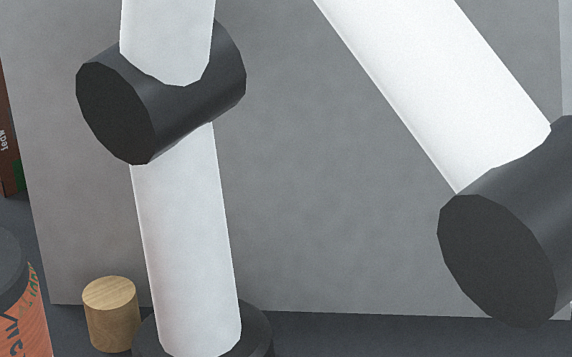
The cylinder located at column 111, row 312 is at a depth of 1.322 m.
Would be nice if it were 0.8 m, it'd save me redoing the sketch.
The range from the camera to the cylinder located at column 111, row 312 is 1.322 m.
